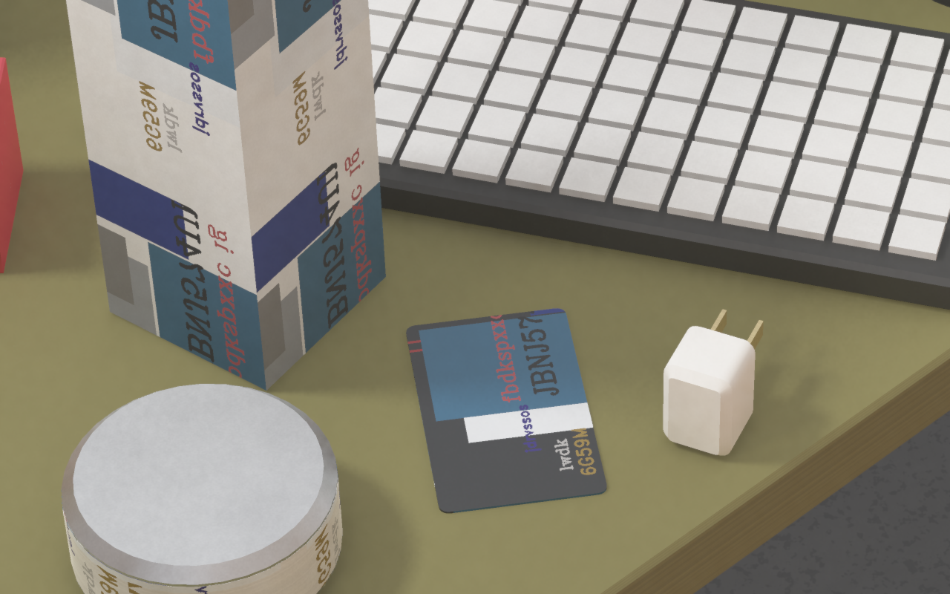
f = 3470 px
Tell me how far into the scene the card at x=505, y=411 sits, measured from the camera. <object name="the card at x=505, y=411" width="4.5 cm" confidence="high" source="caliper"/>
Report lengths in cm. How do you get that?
True size ≈ 4.5 cm (your figure)
Edge pixels: (423, 425), (585, 395)
Apparent size = sqrt((585 - 423)^2 + (425 - 395)^2) = 165 px
Depth = focal length * true size / apparent size = 3470 * 4.5 / 165 = 94.6 cm
